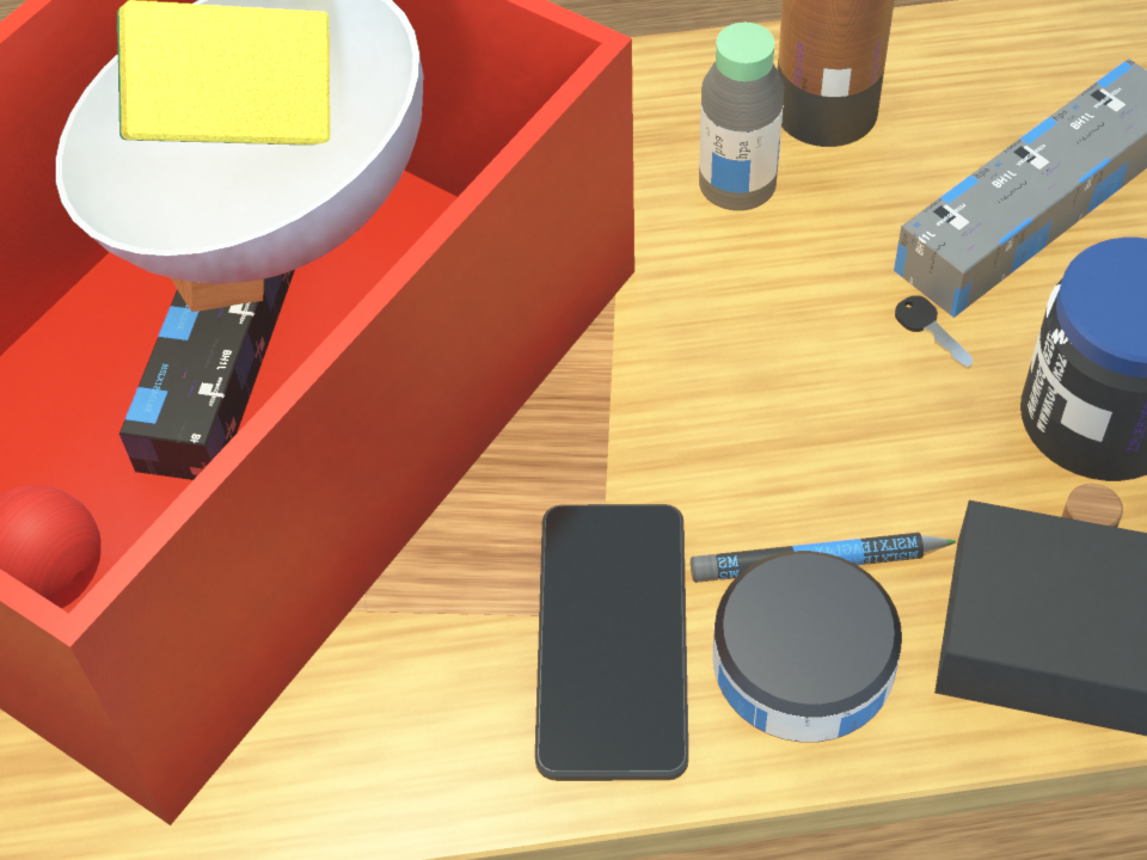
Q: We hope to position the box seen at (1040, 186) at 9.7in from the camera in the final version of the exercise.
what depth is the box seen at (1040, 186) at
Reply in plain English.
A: Depth: 37.9in.
